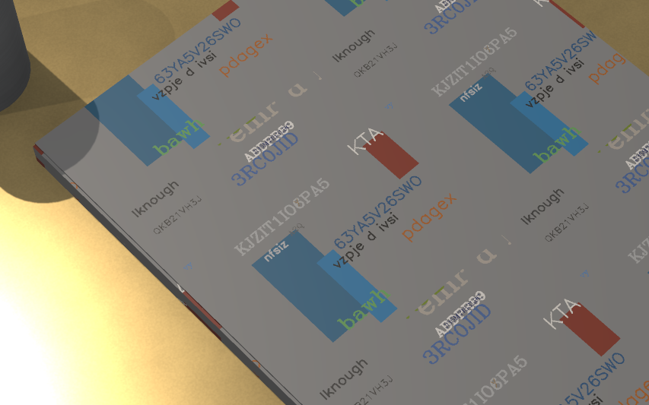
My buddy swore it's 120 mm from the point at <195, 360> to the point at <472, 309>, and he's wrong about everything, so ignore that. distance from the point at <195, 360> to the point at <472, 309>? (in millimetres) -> From the point at <195, 360> to the point at <472, 309> it is 87 mm.
